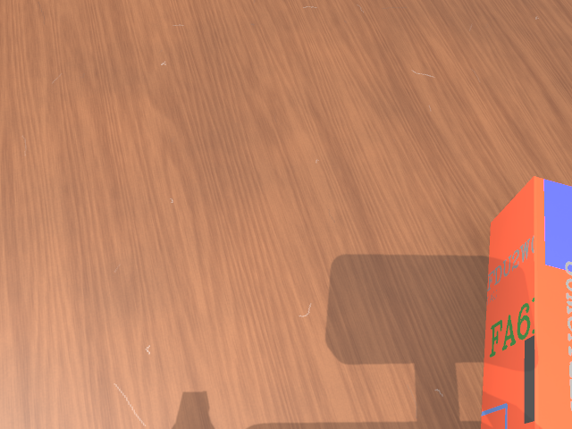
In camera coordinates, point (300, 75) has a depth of 28.2 centimetres.
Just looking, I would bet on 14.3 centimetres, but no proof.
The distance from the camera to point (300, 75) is 28.2 centimetres.
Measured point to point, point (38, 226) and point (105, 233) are 2.8 centimetres apart.
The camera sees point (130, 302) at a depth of 21.1 centimetres.
